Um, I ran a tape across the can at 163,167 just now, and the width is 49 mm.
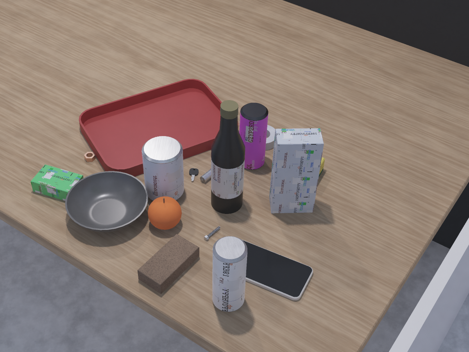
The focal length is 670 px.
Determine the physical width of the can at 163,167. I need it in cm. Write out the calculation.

Actual span ~ 4.9 cm (given)
No estimate is needed, so the answer is 4.9 cm.
